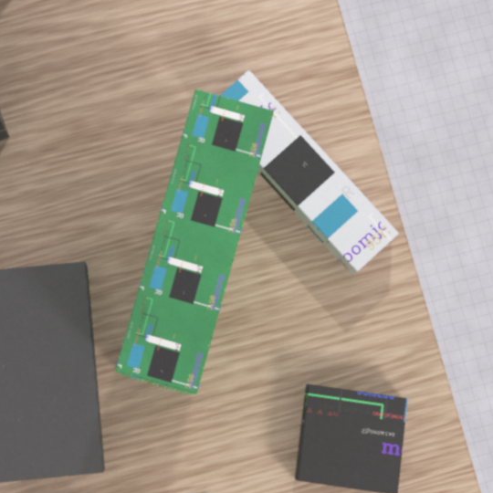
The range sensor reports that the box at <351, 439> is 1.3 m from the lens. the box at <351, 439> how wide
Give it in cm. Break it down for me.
Depth ≈ 130.0 cm (your figure)
Endpoints: (301, 432), (402, 446)
Size in the image = √((402 − 301)² + (446 − 432)²) = 102 px
Focal length ≈ 1570 px
Actual size = depth × size in the image / focal length = 130.0 × 102 / 1570 = 8.4 cm
